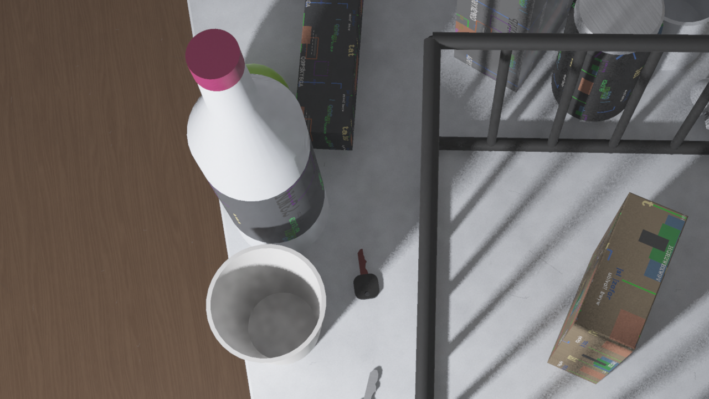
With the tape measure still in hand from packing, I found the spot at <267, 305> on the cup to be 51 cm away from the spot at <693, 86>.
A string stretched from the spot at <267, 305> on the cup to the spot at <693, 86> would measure 51 cm.
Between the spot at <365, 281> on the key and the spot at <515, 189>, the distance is 19 cm.
